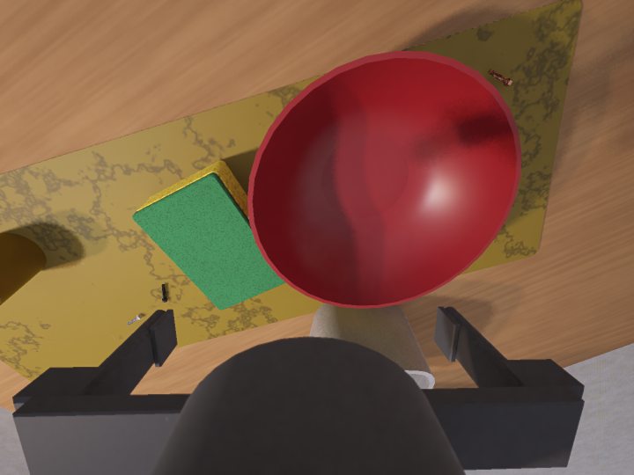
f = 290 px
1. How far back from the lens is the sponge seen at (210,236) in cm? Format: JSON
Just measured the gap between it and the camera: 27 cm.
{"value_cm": 27}
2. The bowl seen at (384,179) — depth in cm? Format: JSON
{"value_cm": 29.7}
